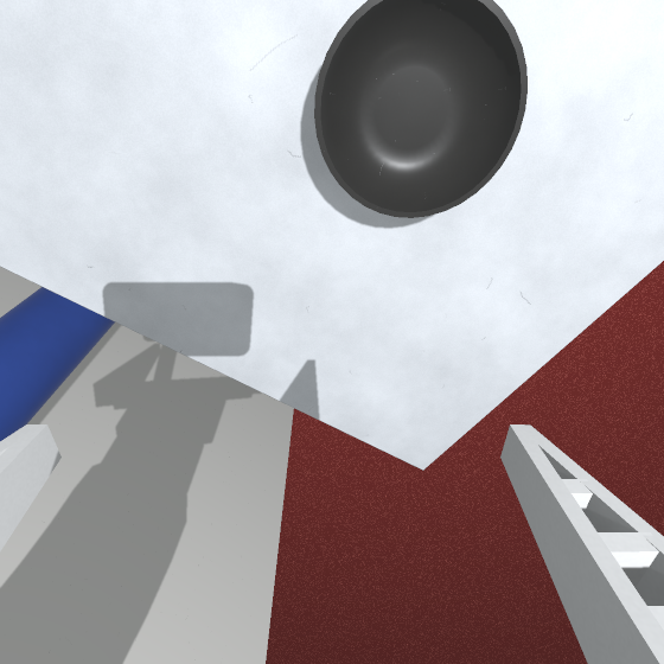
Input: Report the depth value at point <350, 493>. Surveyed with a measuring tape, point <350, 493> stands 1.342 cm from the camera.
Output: It looks closer to 1.342 m, so I'd double-check that 1.342 cm.
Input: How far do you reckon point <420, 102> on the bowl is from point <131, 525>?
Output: 0.517 m
